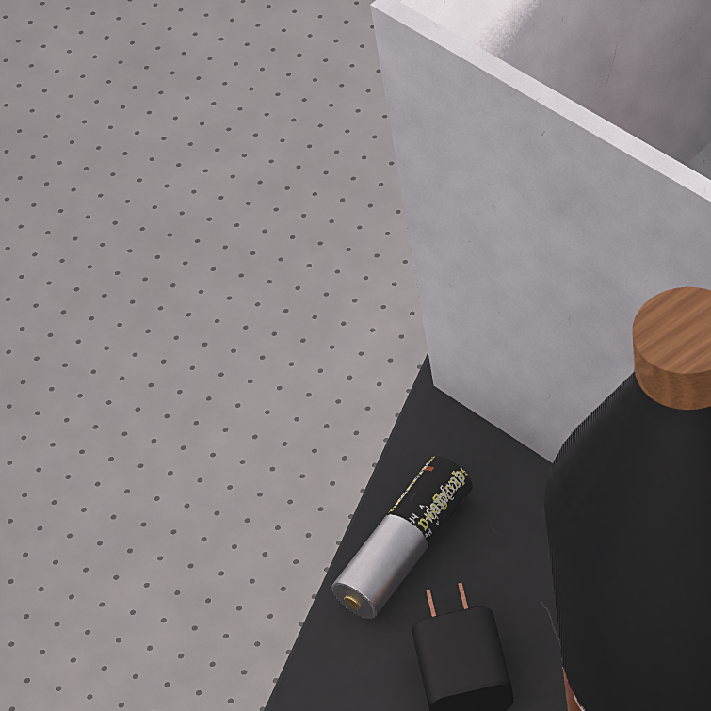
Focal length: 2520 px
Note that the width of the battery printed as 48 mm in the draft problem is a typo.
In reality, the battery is 20 mm wide.
